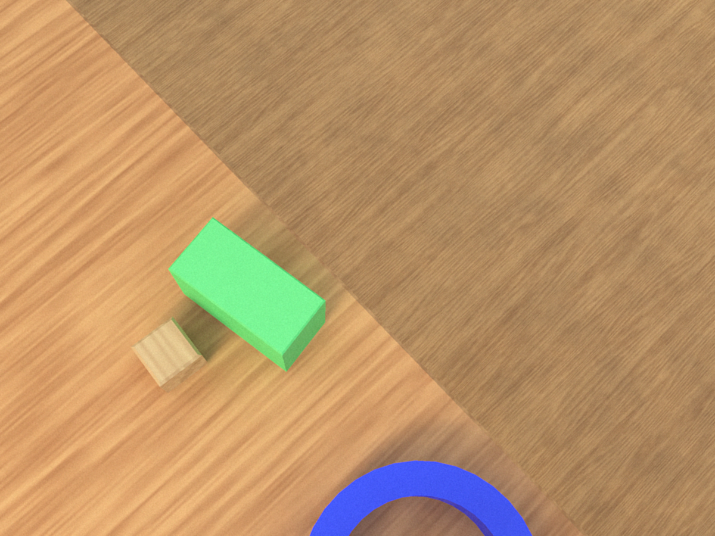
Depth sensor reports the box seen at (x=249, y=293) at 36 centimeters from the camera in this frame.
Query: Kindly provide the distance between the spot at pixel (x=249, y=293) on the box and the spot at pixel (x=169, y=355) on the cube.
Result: 5 centimeters.
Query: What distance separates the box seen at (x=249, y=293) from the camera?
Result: 36 centimeters.
